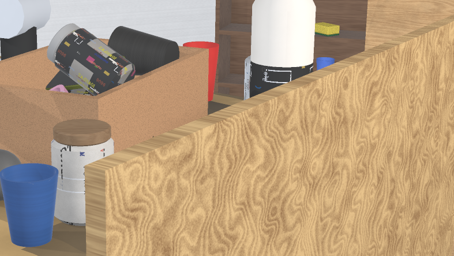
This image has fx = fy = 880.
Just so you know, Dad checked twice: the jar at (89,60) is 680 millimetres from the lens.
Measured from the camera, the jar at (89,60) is 680 millimetres away.
